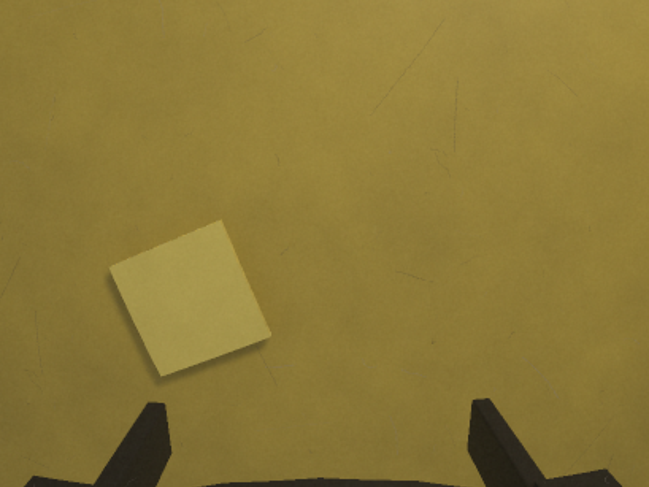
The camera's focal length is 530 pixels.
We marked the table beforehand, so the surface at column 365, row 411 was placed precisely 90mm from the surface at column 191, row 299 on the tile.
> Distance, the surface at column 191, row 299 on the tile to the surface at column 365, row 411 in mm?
90mm.
